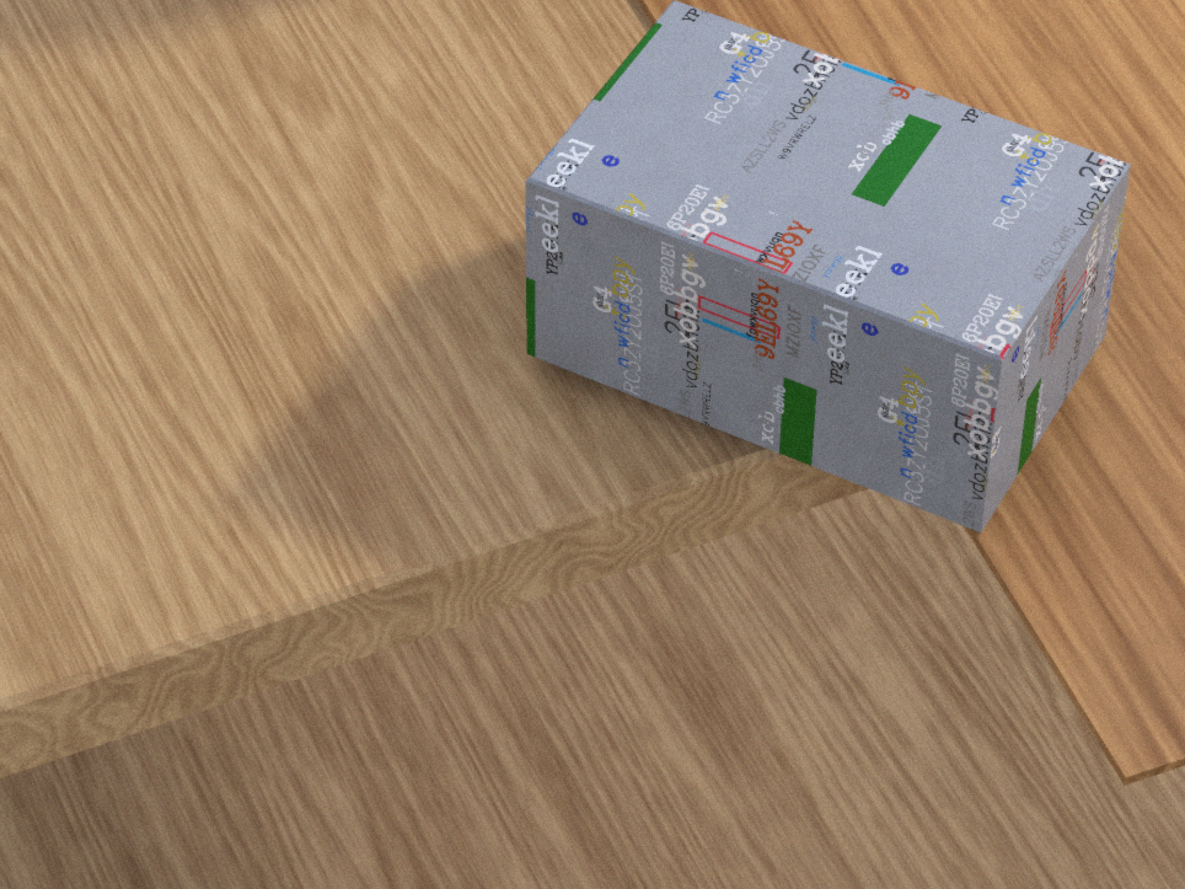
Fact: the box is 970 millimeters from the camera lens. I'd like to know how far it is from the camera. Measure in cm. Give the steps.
Distance from the camera = 97.0 cm (as stated)
So the depth is 97.0 cm.
